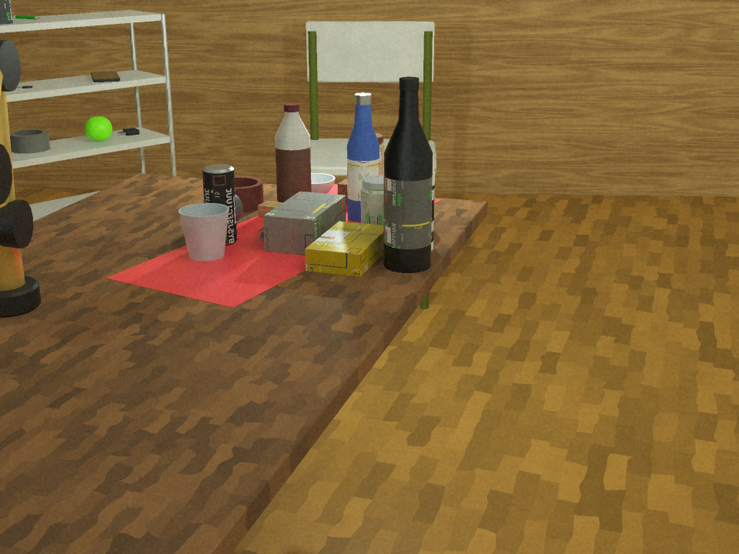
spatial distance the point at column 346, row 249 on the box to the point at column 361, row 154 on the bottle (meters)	0.3
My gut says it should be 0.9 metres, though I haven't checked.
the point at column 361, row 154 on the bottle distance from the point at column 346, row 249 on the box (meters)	0.3
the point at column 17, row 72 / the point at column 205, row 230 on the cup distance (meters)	0.4
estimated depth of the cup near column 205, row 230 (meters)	1.6
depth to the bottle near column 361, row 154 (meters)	1.8
